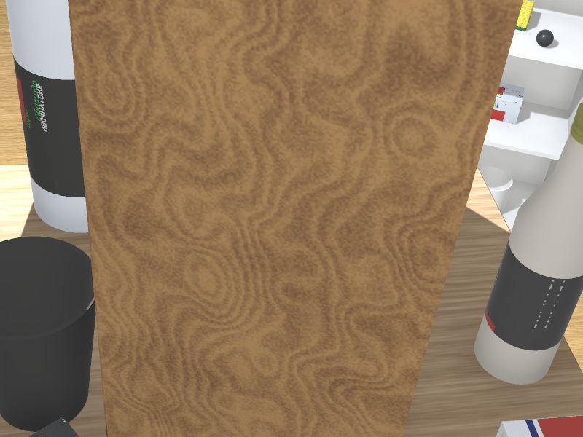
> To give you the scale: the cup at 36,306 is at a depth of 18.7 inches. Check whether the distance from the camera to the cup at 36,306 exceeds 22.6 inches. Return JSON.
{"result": false}
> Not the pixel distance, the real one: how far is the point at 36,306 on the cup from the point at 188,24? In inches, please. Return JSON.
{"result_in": 9.7}
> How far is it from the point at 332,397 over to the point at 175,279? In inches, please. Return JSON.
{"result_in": 3.2}
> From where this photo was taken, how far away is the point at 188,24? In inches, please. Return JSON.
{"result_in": 10.9}
